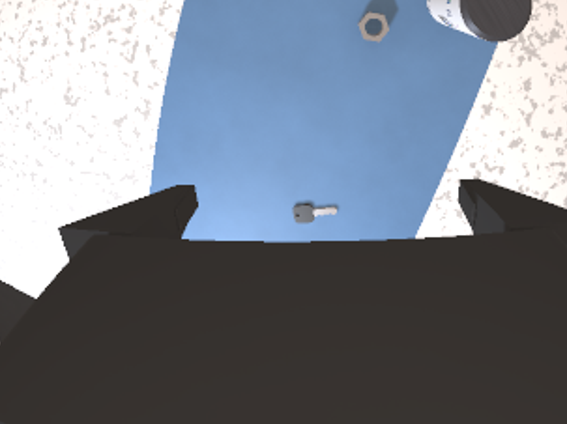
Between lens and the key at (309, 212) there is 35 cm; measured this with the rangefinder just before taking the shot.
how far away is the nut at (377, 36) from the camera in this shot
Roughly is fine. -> approximately 26 cm
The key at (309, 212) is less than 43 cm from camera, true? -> yes
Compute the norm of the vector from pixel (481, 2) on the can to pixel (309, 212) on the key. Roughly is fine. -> approximately 22 cm
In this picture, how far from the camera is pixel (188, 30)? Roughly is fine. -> approximately 29 cm
